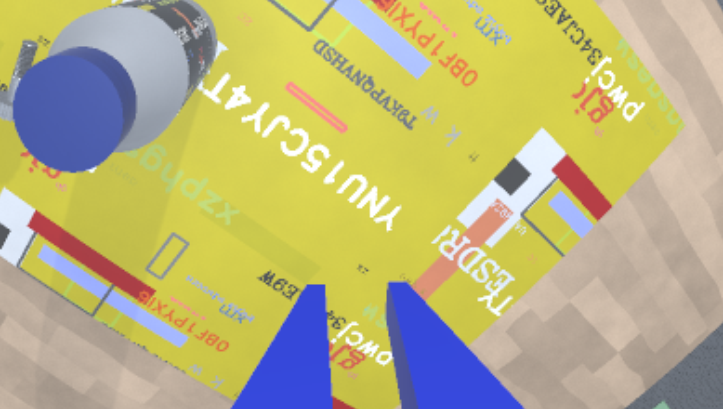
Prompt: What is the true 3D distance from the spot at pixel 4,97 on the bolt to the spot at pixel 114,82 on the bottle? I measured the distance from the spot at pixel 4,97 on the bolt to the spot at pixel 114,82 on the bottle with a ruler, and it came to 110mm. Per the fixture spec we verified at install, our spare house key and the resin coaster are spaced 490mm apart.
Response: 110mm.

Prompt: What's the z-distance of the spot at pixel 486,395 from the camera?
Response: 67mm.

